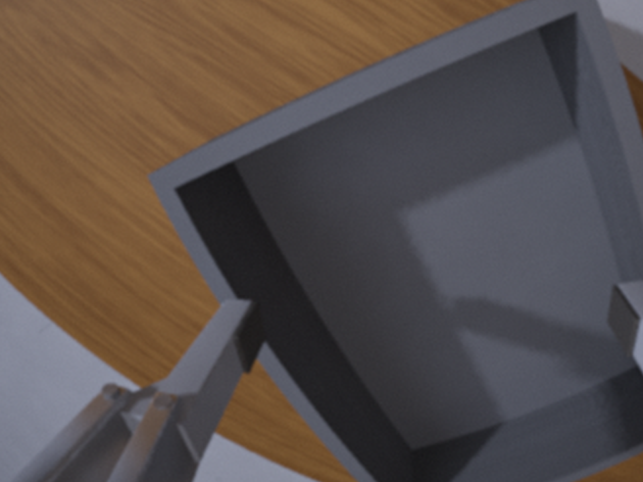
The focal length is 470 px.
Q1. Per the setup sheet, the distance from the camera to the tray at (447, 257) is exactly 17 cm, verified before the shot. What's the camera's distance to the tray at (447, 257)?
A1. It's 17 cm away.

